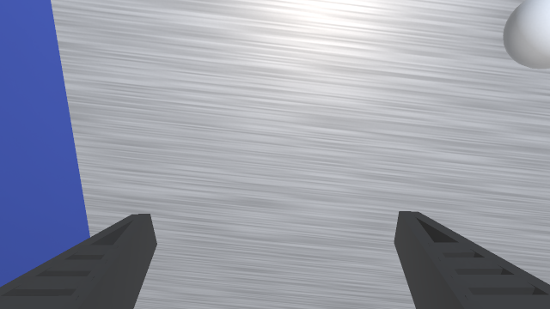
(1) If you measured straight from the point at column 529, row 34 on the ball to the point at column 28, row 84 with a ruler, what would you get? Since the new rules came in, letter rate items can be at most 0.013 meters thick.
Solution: That's roughly 0.213 meters.
